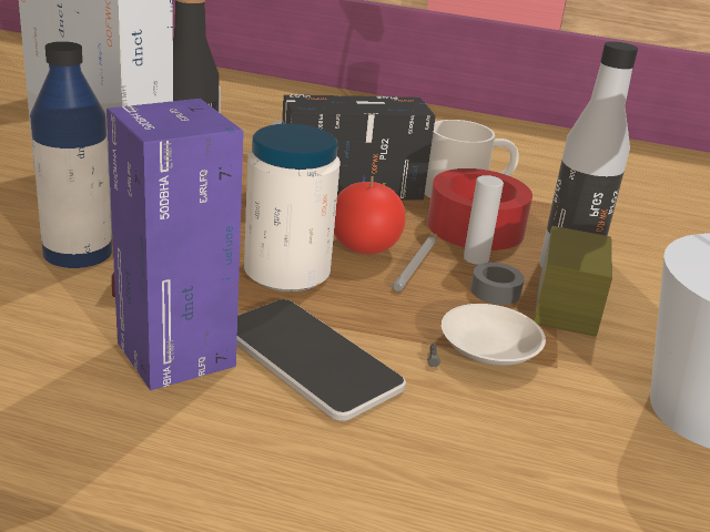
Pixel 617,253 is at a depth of 947 millimeters.
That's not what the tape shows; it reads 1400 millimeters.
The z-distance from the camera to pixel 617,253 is 1400 millimeters.
